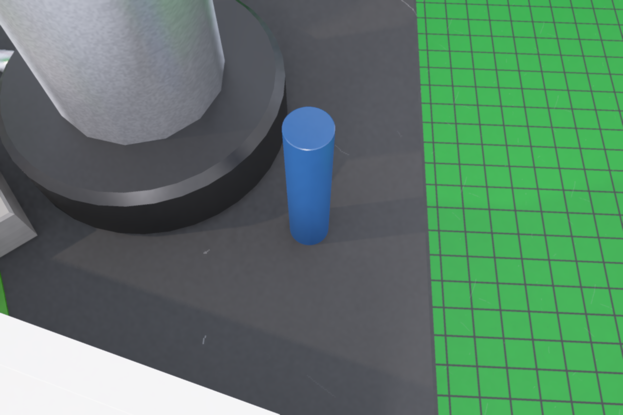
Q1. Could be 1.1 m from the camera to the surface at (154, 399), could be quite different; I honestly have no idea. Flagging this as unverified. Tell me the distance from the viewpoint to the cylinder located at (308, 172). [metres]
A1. 0.187 m

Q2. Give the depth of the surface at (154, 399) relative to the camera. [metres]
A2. 0.143 m

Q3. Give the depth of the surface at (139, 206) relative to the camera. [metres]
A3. 0.22 m

